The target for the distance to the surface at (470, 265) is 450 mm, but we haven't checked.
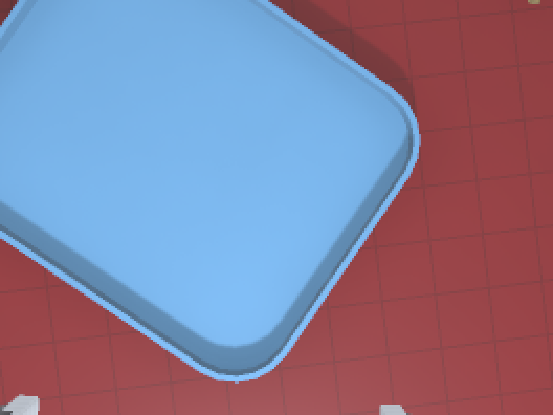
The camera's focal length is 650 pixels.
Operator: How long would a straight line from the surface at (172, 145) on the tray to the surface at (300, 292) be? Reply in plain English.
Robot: The surface at (172, 145) on the tray and the surface at (300, 292) are 123 mm apart.
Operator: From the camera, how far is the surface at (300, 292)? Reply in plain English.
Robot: Along the camera's viewing axis, the surface at (300, 292) is 410 mm out.
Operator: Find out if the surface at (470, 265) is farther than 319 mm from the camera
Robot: Yes
